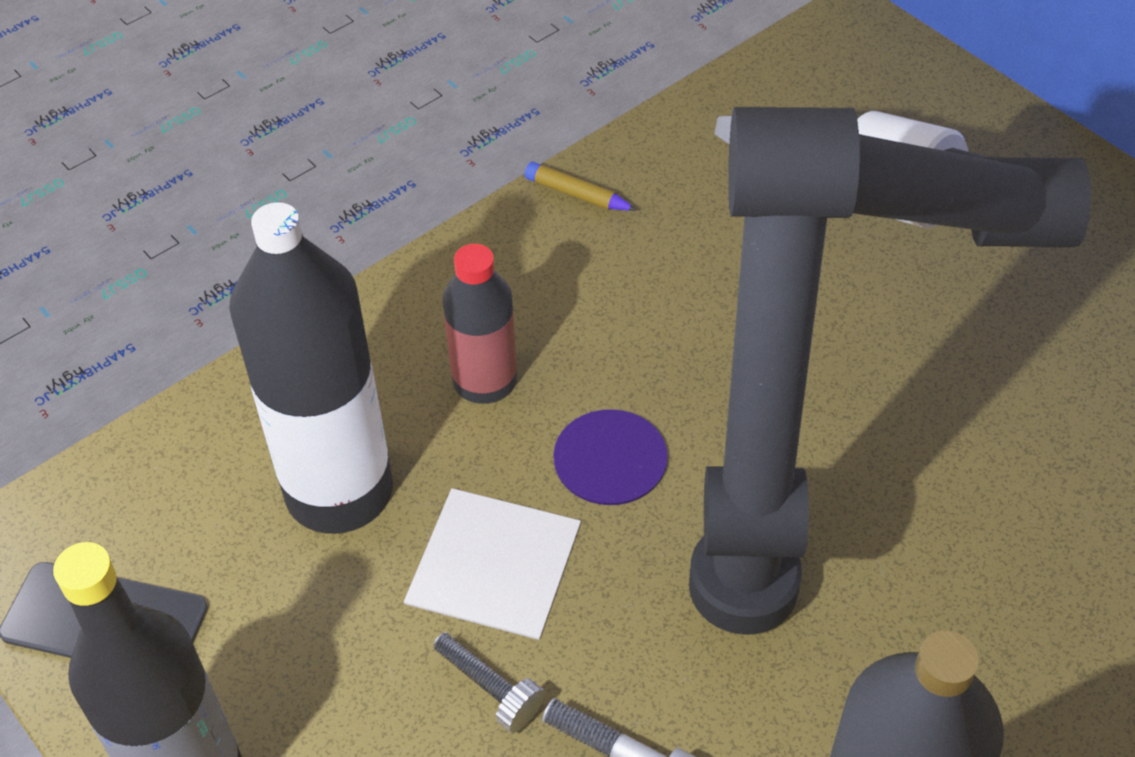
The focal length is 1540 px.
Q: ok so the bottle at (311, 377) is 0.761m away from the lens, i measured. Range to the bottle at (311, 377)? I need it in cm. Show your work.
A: Depth = 76.1 cm (as stated)
Answer: 76.1 cm
